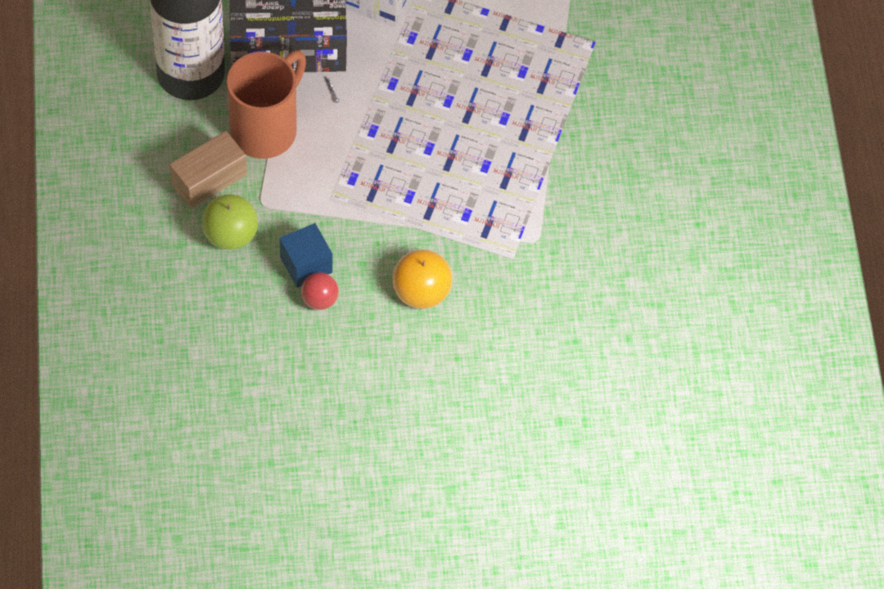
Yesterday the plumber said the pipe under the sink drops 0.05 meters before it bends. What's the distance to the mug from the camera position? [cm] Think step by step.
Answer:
Actual size ≈ 7.1 cm
Edges: (228, 104), (295, 104)
Apparent size = 295 − 228 = 67 px
Focal length ≈ 2640 px
Depth = focal length × actual size / apparent size = 2640 × 7.1 / 67 = 279.8 cm
